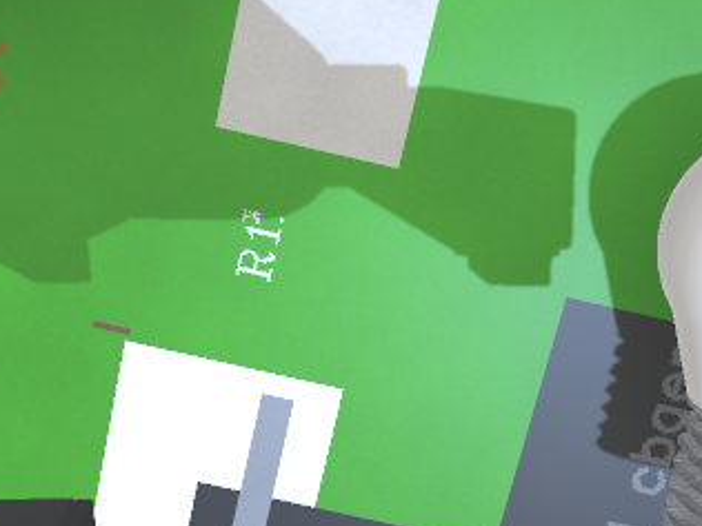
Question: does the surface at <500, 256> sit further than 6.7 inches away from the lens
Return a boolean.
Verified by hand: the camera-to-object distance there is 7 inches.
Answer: true

